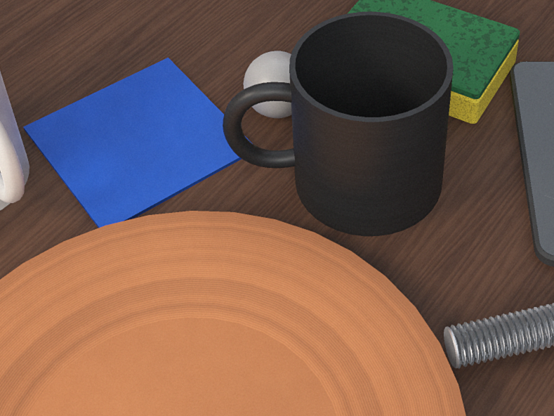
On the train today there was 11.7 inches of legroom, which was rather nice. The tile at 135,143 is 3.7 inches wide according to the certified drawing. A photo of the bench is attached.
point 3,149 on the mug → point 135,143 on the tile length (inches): 4.1
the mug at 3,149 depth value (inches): 18.2
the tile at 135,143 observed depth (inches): 21.9
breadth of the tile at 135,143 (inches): 3.7
